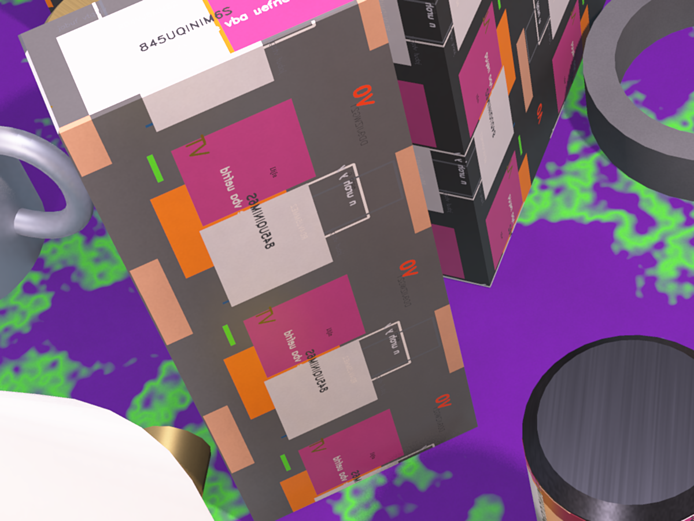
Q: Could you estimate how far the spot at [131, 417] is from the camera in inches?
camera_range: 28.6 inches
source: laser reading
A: 28.6
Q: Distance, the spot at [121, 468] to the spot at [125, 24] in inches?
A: 7.6
